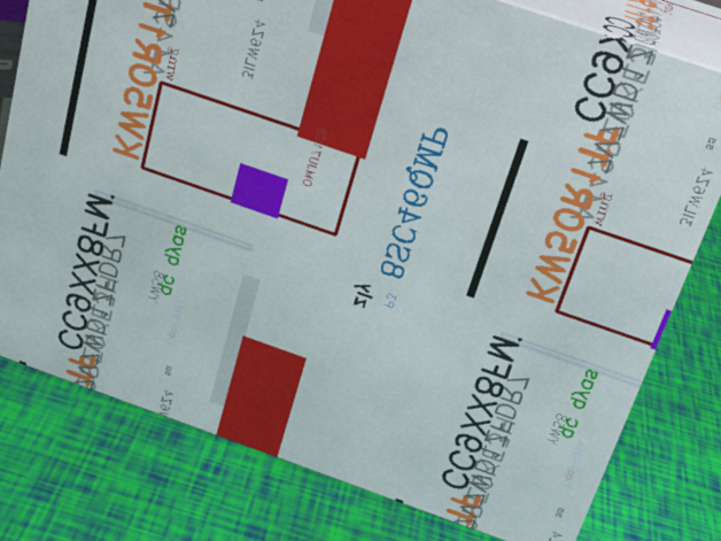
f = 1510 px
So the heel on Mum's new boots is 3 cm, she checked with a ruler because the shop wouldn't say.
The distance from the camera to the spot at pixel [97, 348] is 47.6 cm.
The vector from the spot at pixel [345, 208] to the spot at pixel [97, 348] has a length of 9.8 cm.
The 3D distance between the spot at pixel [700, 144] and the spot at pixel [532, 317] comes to 7.1 cm.
